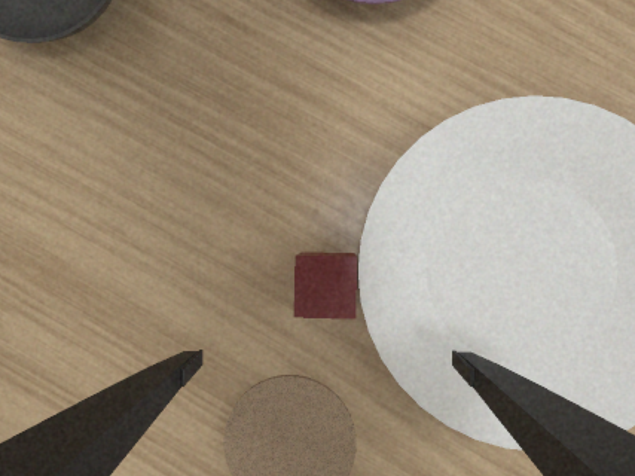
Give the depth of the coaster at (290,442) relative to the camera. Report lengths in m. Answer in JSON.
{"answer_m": 0.28}

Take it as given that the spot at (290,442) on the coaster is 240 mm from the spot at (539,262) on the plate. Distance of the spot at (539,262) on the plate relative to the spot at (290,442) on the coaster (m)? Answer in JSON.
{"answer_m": 0.24}

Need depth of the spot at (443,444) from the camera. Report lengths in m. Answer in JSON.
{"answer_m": 0.28}

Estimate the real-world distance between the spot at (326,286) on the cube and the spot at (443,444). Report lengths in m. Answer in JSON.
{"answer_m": 0.164}

